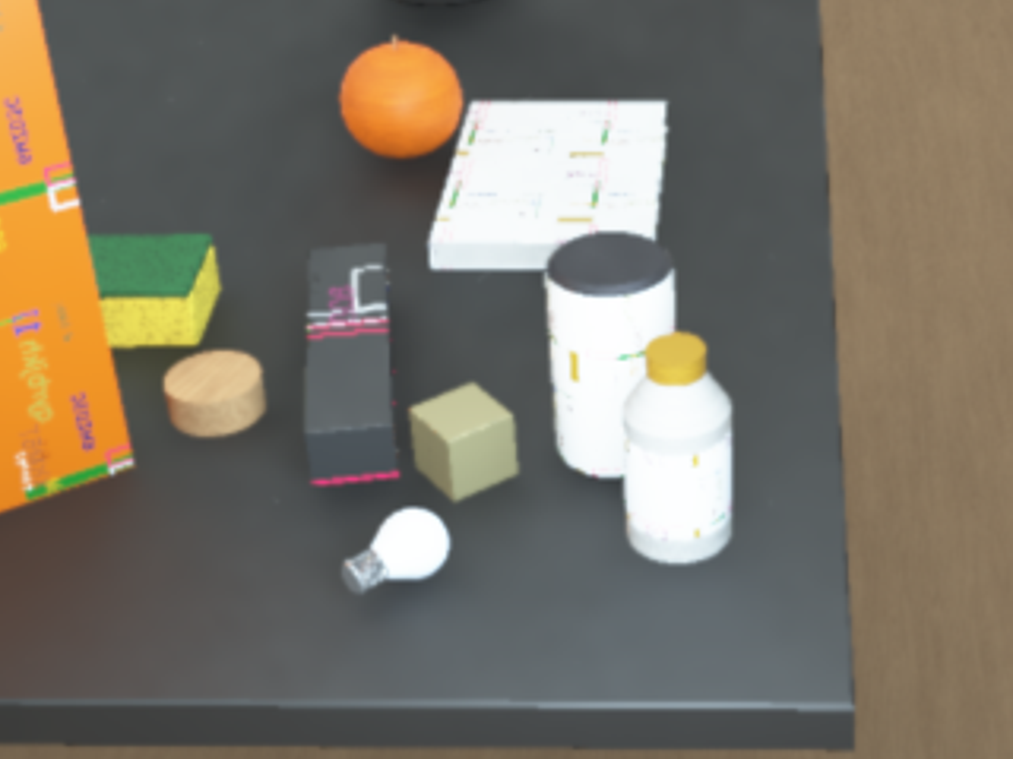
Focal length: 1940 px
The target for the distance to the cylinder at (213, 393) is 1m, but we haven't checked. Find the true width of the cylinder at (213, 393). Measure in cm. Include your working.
Depth ≈ 108.1 cm
Endpoints: (168, 402), (261, 384)
Apparent span = √((261 − 168)² + (402 − 384)²) = 95 px
Actual span = depth × apparent span ÷ focal length = 108.1 × 95 ÷ 1940 = 5.3 cm
